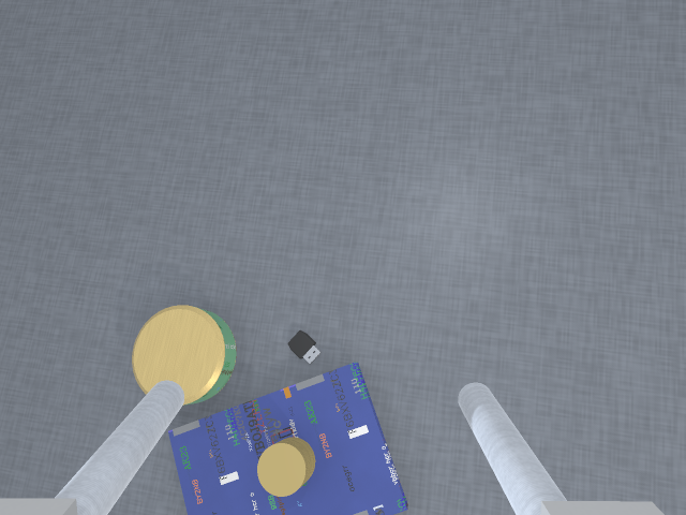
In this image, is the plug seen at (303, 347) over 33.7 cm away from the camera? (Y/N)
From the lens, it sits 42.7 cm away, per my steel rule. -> Y.
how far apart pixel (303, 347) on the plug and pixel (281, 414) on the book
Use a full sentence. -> As the crow flies, pixel (303, 347) on the plug to pixel (281, 414) on the book is 5.9 cm.
